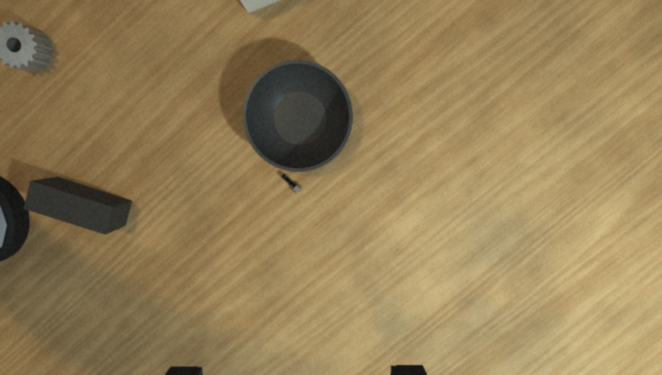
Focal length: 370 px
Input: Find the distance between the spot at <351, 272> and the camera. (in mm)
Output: about 359 mm
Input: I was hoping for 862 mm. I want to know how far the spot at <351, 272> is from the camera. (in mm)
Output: about 359 mm
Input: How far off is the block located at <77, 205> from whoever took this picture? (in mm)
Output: about 313 mm
